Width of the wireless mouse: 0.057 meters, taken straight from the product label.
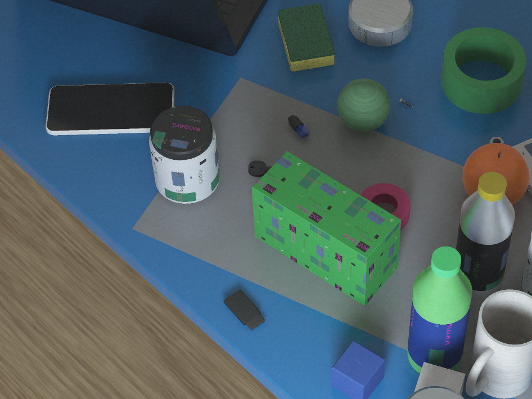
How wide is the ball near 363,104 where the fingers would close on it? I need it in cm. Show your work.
Depth ≈ 177.3 cm
Edge pixels: (337, 105), (390, 105)
Size in the image = 390 - 337 = 53 px
Focal length ≈ 1430 px
True size = depth · size in the image / focal length = 177.3 · 53 / 1430 = 6.6 cm
